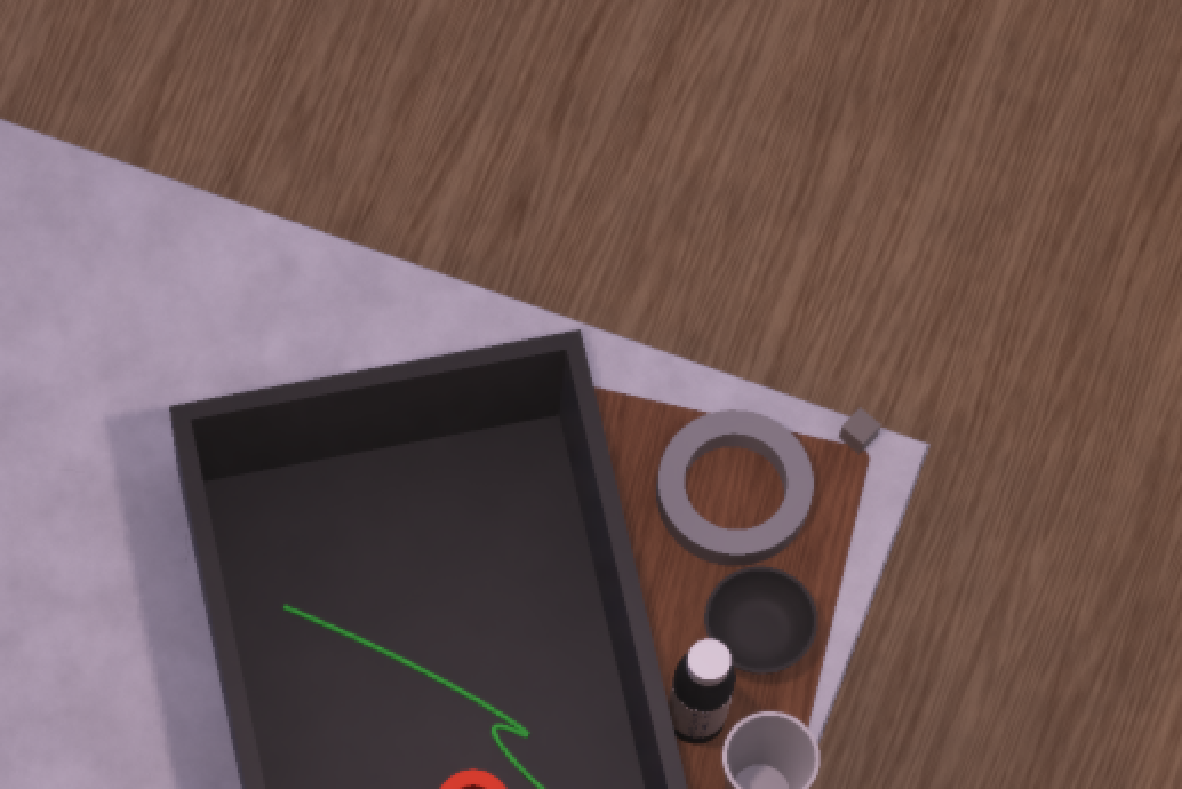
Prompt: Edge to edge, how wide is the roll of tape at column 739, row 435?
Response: The roll of tape at column 739, row 435 has a width of 0.11 meters.

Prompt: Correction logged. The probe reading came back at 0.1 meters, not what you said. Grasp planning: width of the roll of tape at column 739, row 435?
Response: The span of the roll of tape at column 739, row 435 from edge to edge is 0.1 meters.

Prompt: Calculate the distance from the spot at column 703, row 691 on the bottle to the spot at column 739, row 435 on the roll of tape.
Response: Going straight from the spot at column 703, row 691 on the bottle to the spot at column 739, row 435 on the roll of tape covers 0.21 meters.

